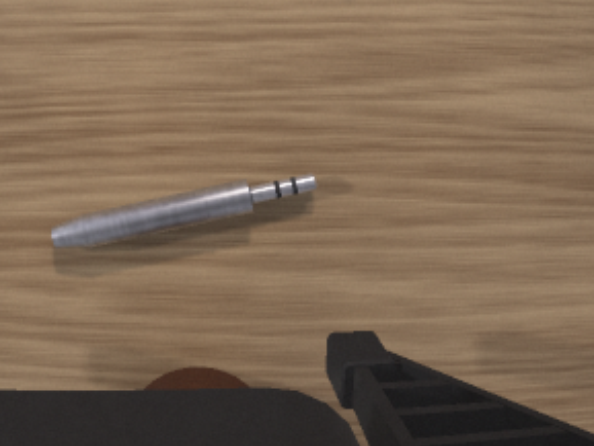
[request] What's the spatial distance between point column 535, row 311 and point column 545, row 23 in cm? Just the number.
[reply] 6.5
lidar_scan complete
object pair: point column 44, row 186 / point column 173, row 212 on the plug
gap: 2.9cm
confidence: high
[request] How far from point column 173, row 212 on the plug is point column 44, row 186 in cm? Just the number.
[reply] 2.9
